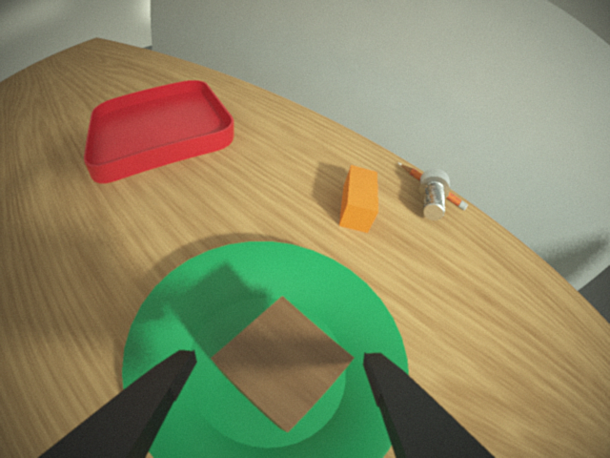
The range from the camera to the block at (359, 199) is 0.204 m.
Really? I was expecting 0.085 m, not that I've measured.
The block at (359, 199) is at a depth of 0.204 m.
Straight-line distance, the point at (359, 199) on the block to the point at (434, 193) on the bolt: 0.081 m.
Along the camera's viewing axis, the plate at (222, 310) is 0.155 m out.
